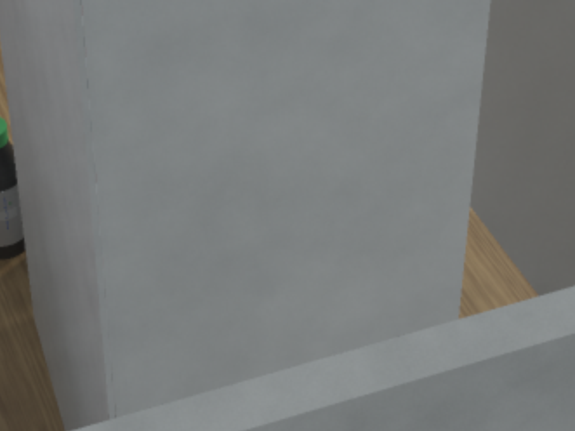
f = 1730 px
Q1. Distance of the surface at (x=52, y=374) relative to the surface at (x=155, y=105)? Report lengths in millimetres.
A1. 510

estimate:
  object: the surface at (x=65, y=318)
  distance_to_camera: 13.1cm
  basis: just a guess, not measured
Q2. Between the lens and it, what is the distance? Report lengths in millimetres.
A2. 1120

